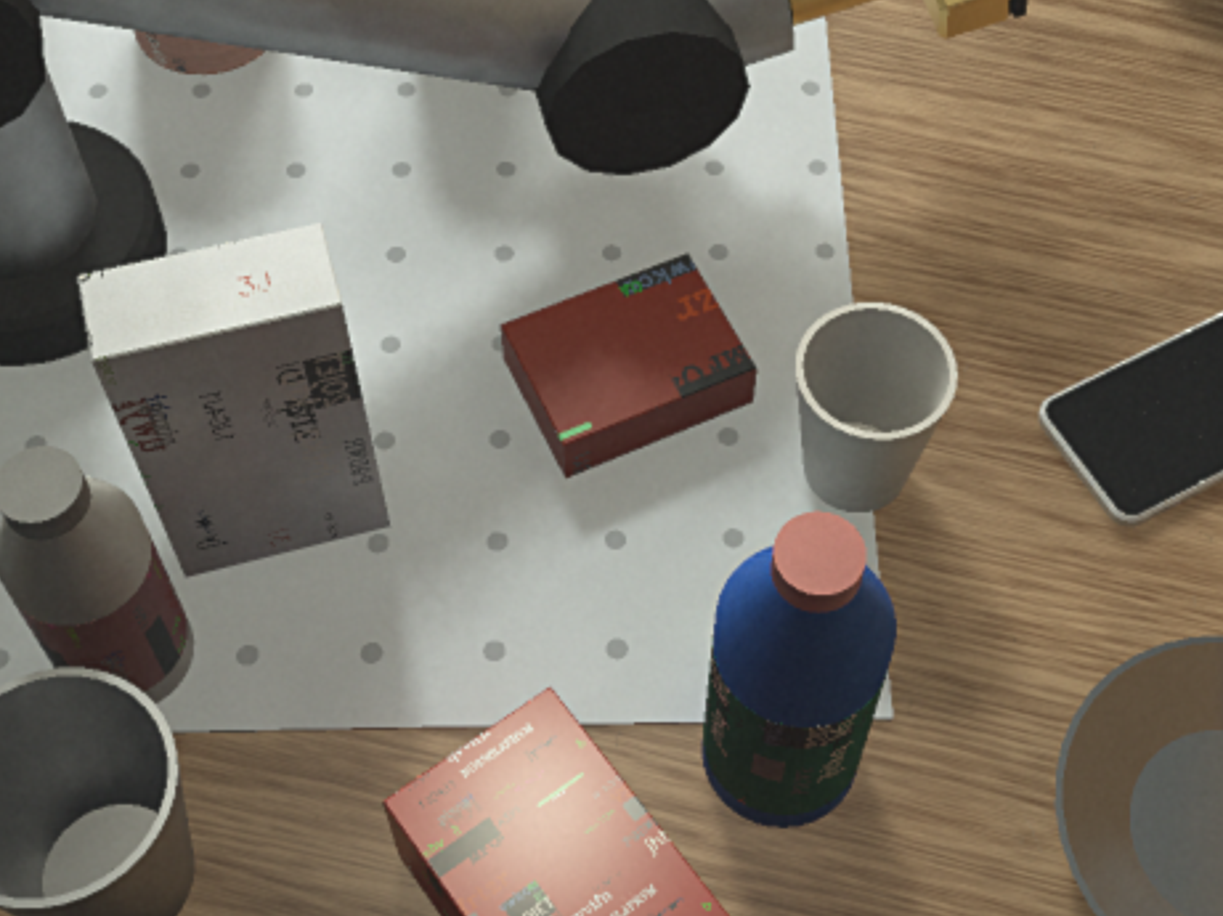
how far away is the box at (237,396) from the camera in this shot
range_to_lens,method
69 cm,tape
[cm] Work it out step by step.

Distance from the camera ≈ 69.0 cm (as stated)
There's nothing to calculate: the depth is 69.0 cm.
